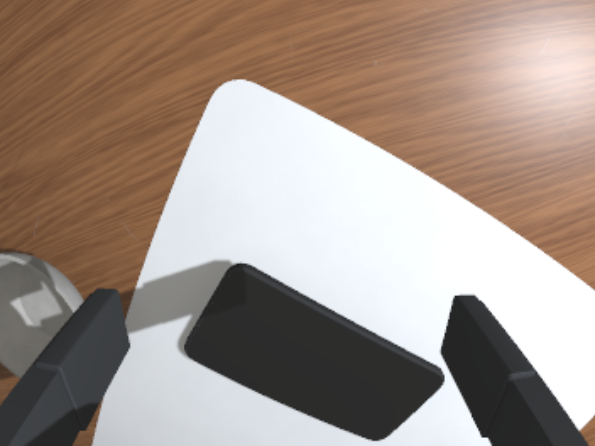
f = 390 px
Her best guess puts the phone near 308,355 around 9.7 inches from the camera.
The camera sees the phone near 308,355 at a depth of 8.8 inches.
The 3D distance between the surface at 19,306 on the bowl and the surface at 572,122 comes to 14.8 inches.
